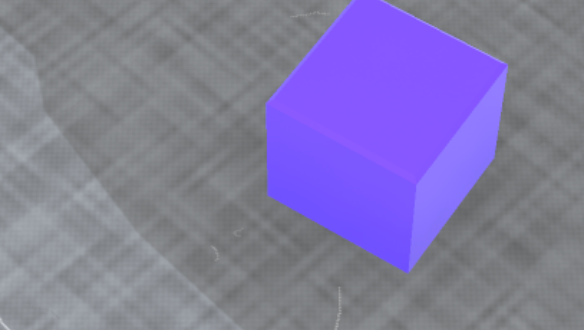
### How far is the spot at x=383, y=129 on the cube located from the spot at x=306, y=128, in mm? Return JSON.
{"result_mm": 14}

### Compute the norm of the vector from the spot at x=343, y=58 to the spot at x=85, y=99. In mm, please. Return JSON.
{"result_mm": 62}

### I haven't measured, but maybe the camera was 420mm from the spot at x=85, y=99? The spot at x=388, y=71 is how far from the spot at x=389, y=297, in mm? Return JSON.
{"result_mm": 44}

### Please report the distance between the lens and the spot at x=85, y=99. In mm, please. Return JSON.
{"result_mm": 407}

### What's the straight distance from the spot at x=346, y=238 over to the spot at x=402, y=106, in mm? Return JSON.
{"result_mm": 34}

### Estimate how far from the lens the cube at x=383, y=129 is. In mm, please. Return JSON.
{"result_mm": 364}

